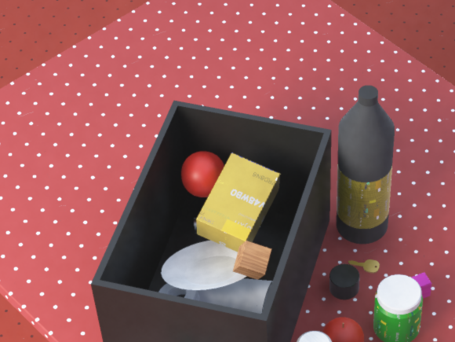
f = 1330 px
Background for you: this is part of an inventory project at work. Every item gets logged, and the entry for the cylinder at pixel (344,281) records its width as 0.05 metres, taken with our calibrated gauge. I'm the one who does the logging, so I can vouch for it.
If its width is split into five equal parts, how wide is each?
It works out to 0.01 metres.
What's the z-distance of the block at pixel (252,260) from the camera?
The camera is 2.12 metres from the block at pixel (252,260).
